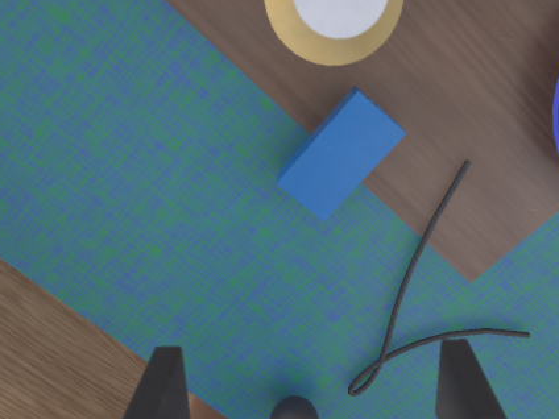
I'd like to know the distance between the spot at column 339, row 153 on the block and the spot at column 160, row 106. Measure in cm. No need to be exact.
12
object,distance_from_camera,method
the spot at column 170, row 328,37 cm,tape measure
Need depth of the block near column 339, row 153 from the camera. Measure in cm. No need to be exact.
28
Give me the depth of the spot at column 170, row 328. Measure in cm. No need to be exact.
37
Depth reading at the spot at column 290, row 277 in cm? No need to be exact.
34
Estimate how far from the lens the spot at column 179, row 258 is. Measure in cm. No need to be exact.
34
